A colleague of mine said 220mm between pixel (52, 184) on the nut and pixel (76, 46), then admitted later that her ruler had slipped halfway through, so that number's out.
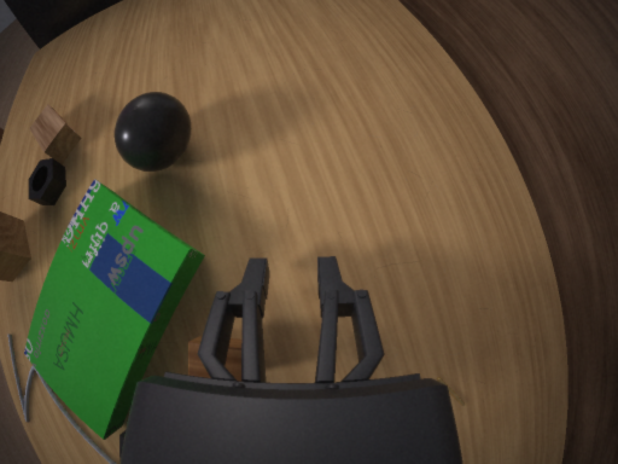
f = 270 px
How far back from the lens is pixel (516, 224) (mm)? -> It's about 197mm away.
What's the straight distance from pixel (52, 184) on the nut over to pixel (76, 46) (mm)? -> It comes to 259mm.
